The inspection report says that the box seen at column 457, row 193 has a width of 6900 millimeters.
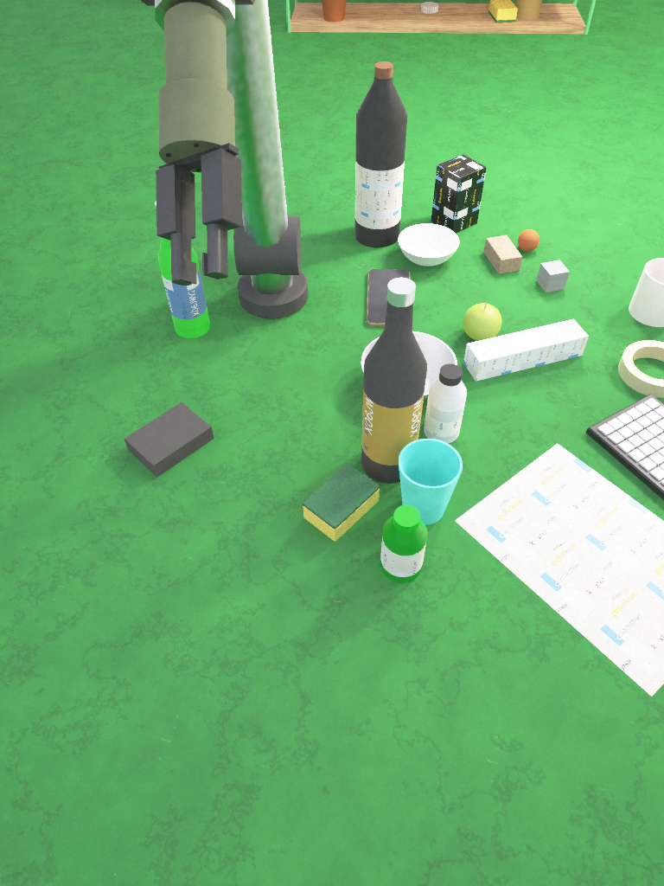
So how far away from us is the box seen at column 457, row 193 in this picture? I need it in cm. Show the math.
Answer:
6900 millimeters can't be right, so I'll go by the picture.
Physical size: about 9.0 cm
Edge pixels: (434, 190), (480, 197)
Apparent size = sqrt((480 - 434)^2 + (197 - 190)^2) = 47 px
Focal length: about 670 px
Depth = focal length * physical size / apparent size = 670 * 9.0 / 47 = 128.3 cm
